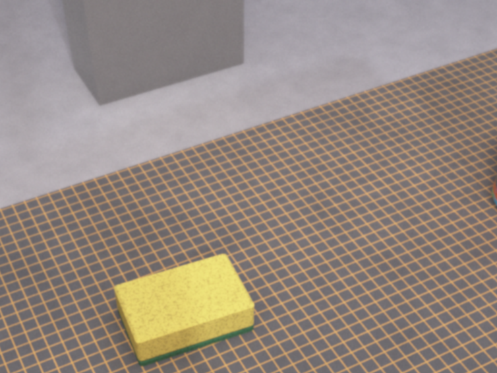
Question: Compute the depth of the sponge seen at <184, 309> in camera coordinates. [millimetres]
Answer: 590 mm

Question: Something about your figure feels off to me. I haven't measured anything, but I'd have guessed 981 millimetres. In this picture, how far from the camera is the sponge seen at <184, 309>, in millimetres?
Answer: 590 mm

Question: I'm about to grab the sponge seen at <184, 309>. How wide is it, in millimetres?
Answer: 65 mm

